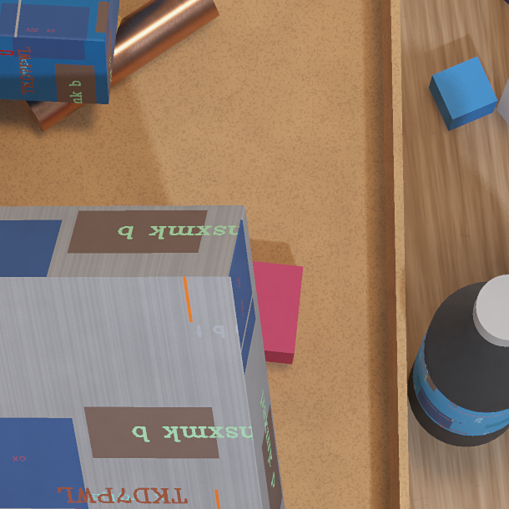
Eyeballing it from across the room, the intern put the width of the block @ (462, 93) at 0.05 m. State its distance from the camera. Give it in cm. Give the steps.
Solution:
Physical span ≈ 2.9 cm
Edges: (437, 105), (488, 82)
Span in pixels = √((488 - 437)² + (105 - 82)²) = 56 px
Focal length ≈ 3360 px
Depth = focal length · physical span / span in pixels = 3360 · 2.9 / 56 = 174.0 cm
